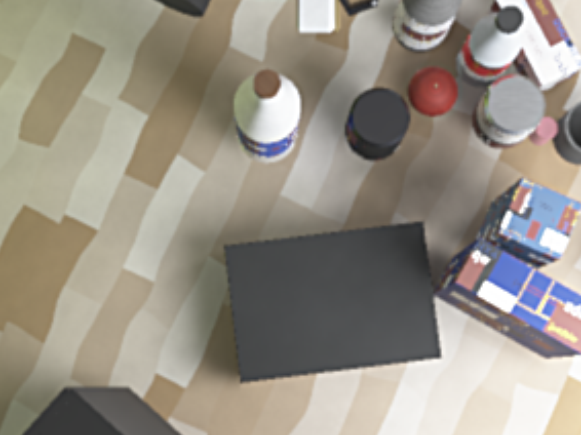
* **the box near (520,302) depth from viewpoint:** 1.55 meters
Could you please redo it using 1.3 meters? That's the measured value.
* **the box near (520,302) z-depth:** 1.3 meters
